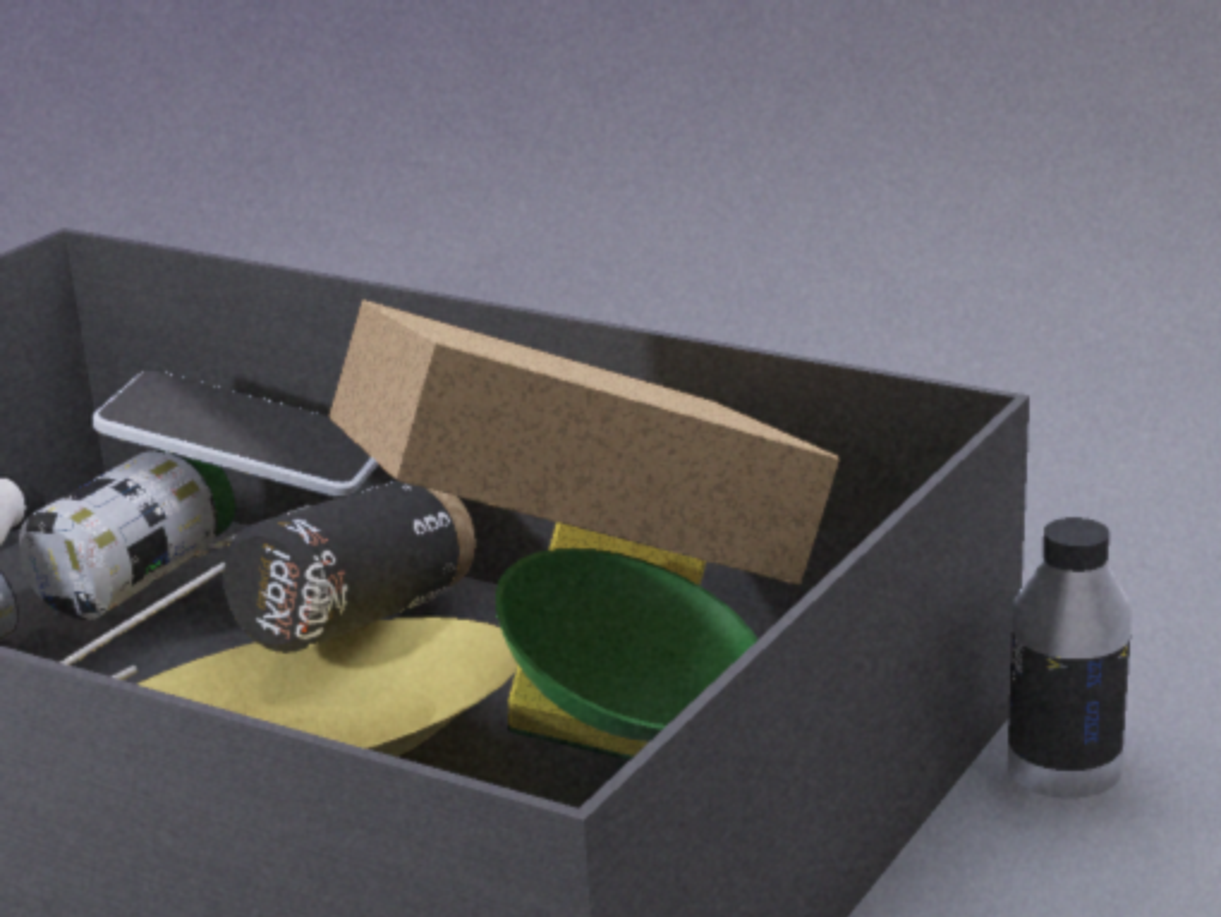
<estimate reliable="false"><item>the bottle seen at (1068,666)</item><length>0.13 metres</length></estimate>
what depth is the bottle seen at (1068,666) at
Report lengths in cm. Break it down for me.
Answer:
Actual size ≈ 13.2 cm
Edges: (1063, 796), (1077, 519)
Size in the image = √((1077 − 1063)² + (796 − 519)²) = 277 px
Focal length ≈ 2220 px
Depth = focal length × actual size / size in the image = 2220 × 13.2 / 277 = 105.8 cm
